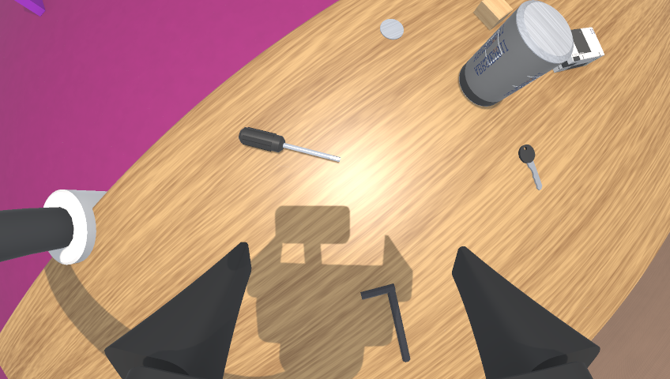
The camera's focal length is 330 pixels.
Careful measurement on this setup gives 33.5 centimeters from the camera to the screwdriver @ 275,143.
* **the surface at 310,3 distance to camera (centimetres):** 116
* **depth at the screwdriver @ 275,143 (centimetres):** 33.5
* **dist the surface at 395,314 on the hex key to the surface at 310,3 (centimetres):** 120.4
